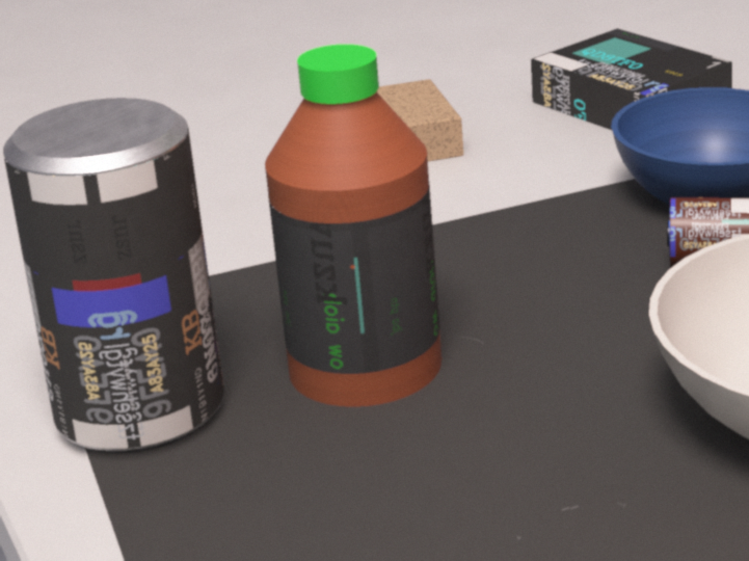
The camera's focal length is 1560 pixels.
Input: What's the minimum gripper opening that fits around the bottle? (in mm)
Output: approx. 61 millimeters
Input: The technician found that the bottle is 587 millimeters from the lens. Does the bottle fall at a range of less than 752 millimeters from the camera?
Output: yes
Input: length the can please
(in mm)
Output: approx. 133 millimeters
